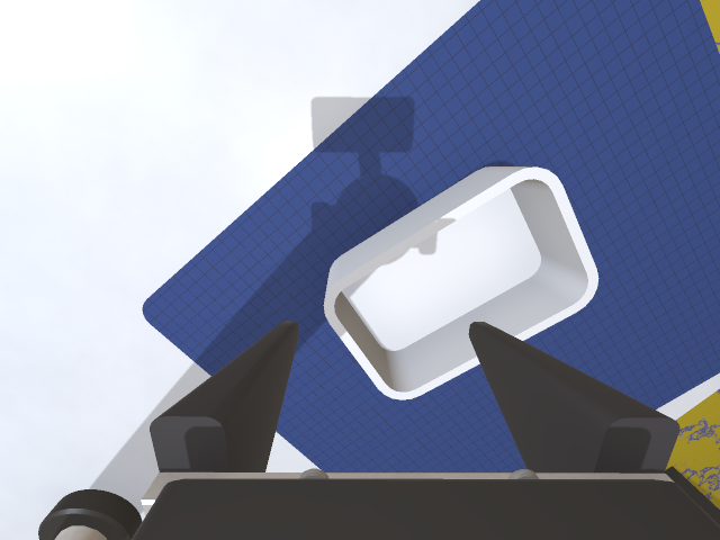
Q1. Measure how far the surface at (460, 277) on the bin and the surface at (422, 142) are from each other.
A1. 11.3 cm

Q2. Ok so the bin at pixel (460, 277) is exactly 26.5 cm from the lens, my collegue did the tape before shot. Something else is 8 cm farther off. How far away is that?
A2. 34.5 cm

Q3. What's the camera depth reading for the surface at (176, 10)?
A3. 20.7 cm

